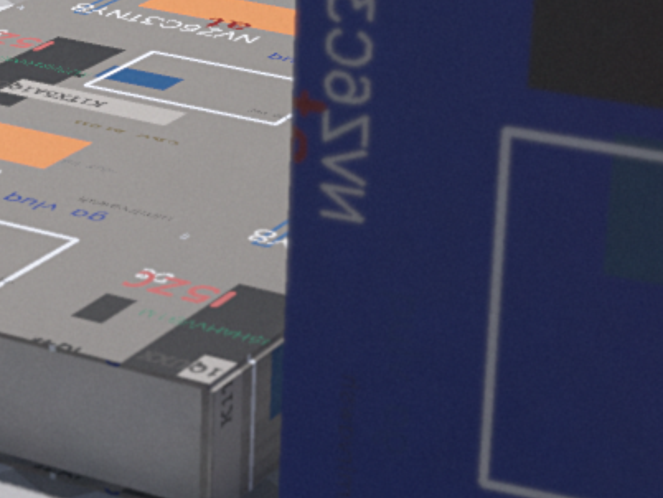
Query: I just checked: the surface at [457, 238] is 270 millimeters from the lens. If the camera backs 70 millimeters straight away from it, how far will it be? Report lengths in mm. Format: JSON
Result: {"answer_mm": 340}
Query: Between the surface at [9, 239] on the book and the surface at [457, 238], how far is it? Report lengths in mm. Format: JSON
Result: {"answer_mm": 189}
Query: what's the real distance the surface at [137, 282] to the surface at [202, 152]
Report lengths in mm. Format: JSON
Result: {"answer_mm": 64}
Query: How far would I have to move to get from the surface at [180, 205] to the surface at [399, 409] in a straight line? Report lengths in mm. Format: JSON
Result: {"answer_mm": 190}
